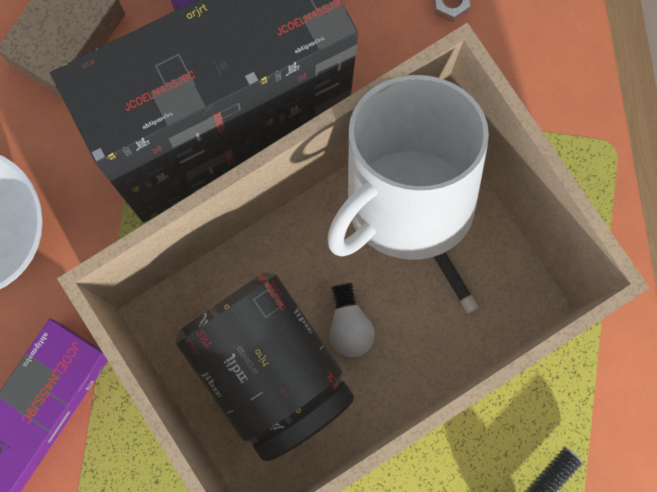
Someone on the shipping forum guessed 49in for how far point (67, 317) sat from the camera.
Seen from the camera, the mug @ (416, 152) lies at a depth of 33.4in.
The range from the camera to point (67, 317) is 36.3in.
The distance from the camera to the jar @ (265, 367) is 31.1in.
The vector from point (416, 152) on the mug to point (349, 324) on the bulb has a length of 5.3in.
